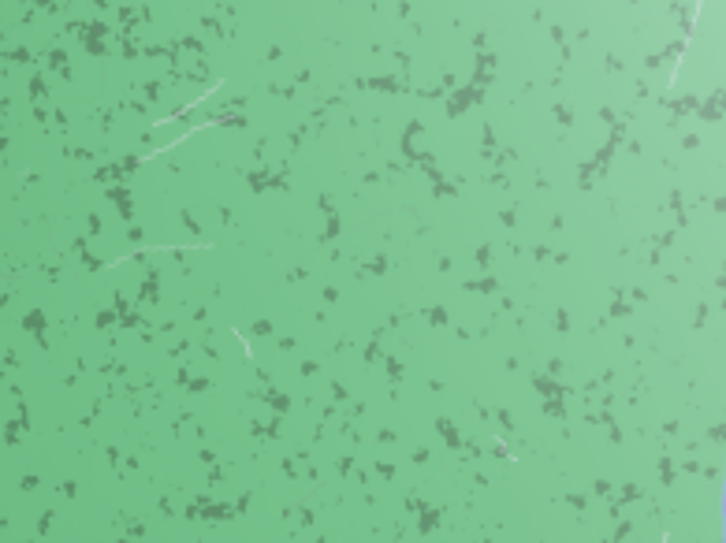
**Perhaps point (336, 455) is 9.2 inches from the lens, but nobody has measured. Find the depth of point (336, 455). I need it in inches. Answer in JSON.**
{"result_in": 8.2}

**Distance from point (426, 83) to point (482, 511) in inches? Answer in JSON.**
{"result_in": 2.6}

